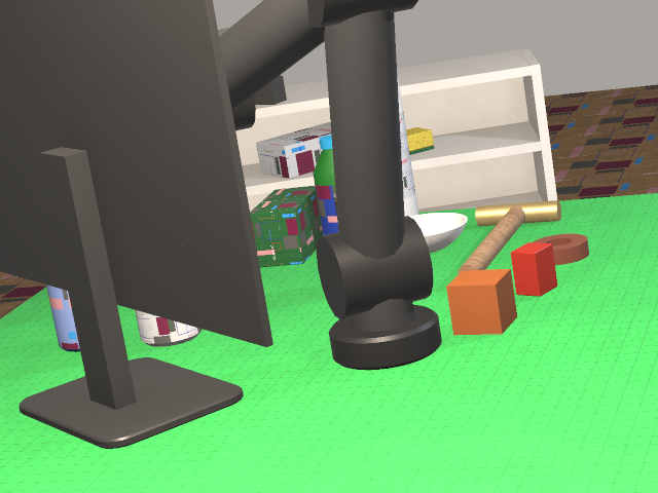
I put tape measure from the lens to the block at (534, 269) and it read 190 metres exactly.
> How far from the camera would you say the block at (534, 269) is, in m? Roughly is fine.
190 metres can't be right. It looks like about 1.9 metres.
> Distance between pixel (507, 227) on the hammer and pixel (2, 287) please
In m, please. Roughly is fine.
3.1 metres.
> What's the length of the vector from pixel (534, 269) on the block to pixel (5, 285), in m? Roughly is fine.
3.3 metres.
